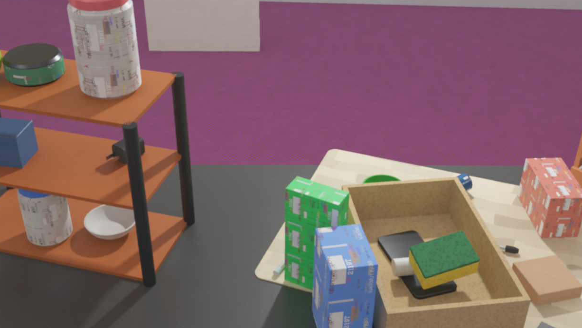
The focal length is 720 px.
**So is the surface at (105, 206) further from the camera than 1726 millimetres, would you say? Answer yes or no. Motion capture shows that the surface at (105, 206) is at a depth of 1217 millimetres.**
no

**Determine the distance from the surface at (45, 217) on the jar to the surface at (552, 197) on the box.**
about 810 millimetres

